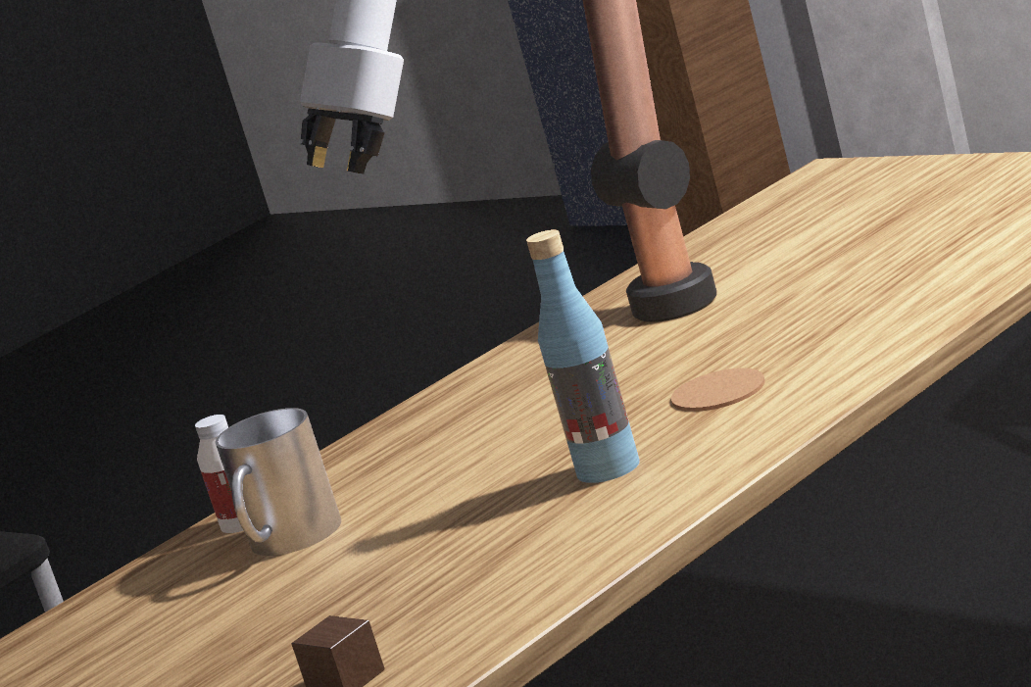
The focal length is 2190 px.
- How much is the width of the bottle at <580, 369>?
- 0.06 m
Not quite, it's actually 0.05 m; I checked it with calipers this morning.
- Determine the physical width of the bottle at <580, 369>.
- 0.05 m
